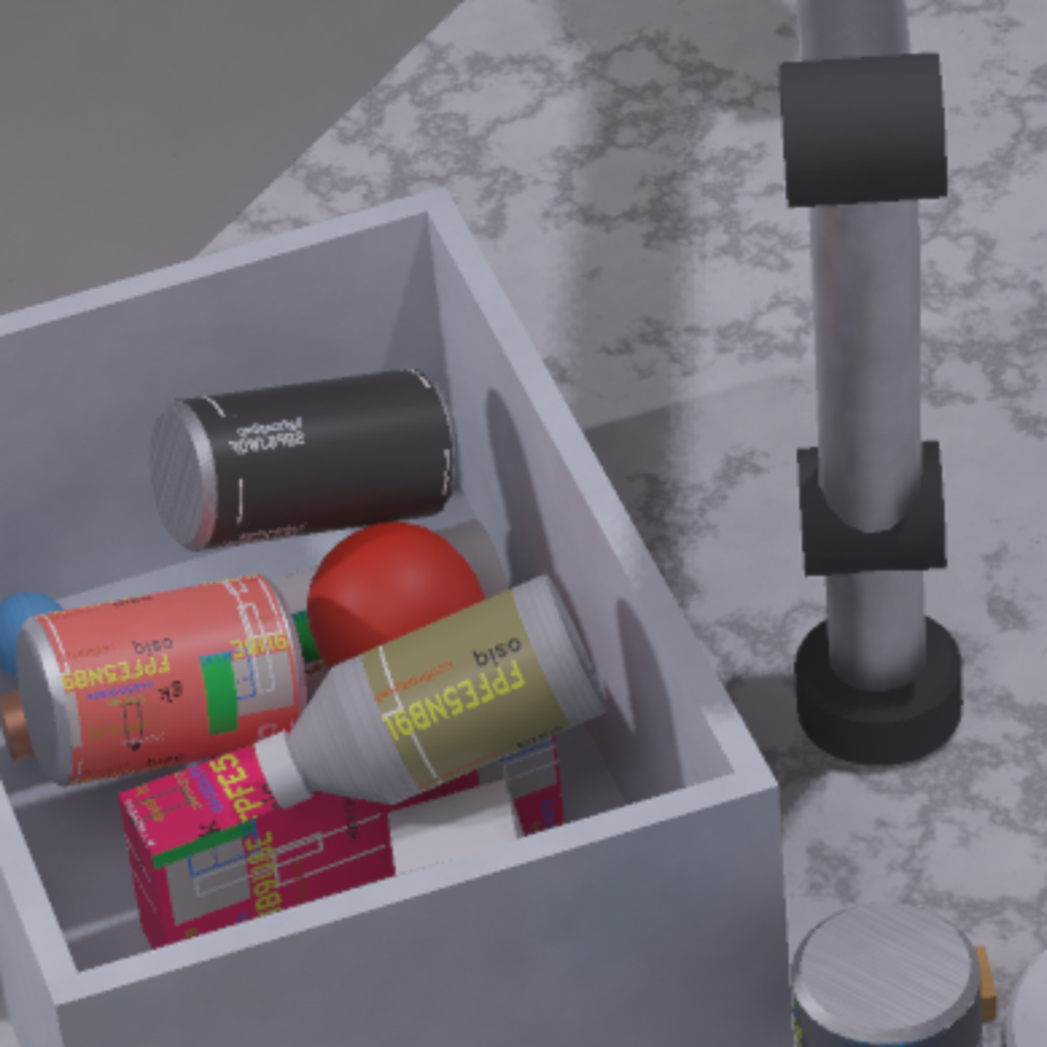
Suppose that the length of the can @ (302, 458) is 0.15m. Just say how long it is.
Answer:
The longest visible dimension of the can @ (302, 458) is 0.15m.
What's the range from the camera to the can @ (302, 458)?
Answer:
The z-distance from the camera to the can @ (302, 458) is 2.64m.
